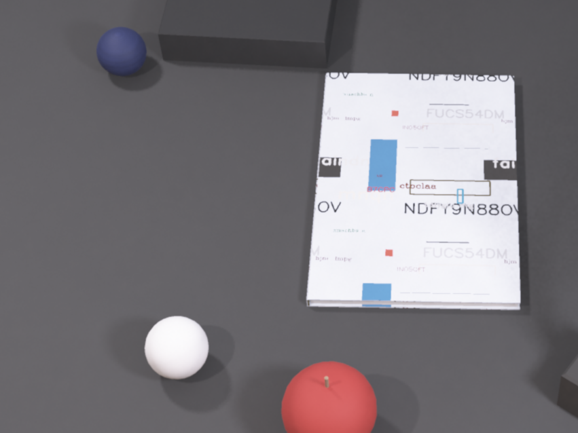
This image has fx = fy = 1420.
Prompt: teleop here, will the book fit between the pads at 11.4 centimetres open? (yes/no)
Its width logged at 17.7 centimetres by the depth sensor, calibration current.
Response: No.

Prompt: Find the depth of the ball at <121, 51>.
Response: 131.1 centimetres.

